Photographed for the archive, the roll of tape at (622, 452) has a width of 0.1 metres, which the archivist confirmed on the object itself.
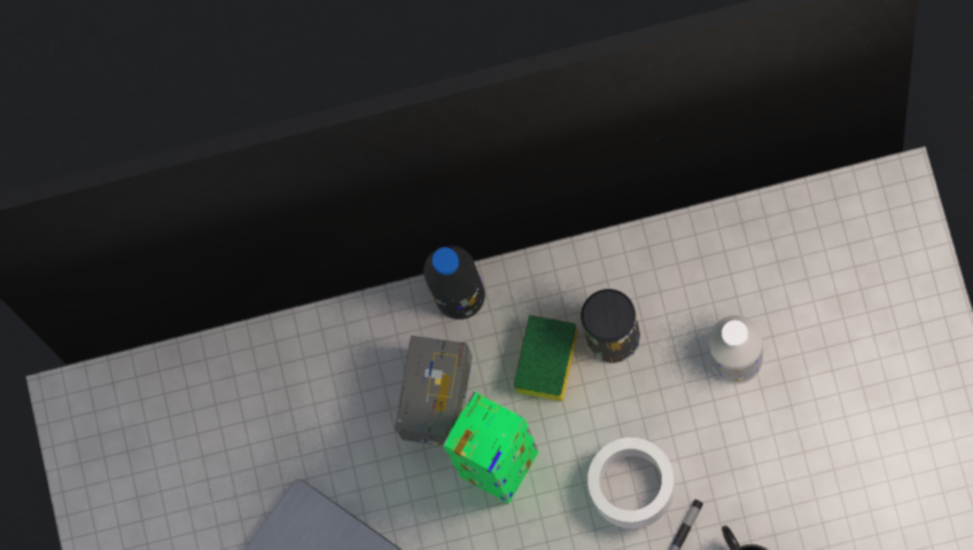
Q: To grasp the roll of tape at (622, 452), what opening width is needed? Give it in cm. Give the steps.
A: Real size ≈ 10.0 cm, as given
No estimate is needed, so the answer is 10.0 cm.
